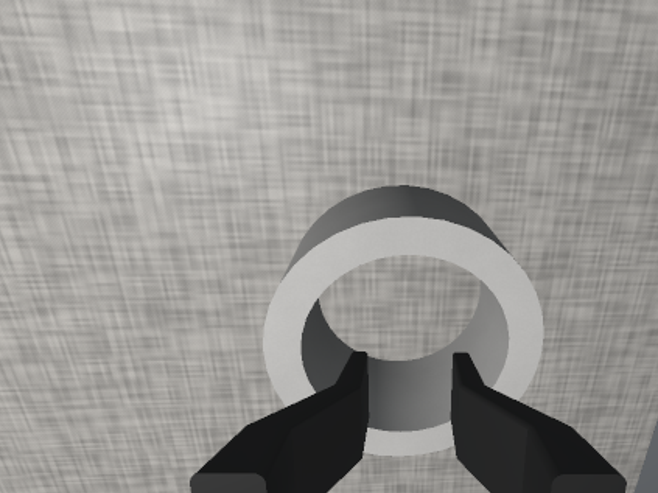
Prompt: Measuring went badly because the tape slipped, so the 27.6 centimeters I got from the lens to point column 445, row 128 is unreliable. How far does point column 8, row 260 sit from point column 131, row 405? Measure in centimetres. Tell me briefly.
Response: 8.4 centimeters

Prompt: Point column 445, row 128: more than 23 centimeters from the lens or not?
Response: No

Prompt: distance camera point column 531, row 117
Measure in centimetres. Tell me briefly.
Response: 16.2 centimeters or so.

